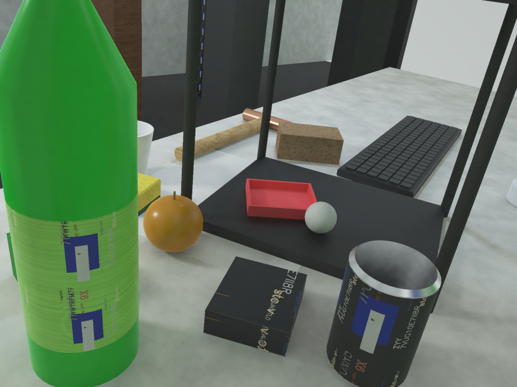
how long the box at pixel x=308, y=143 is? 116 mm
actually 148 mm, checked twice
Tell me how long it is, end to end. 148 mm
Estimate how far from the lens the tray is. 822 mm
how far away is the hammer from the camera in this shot 1073 mm
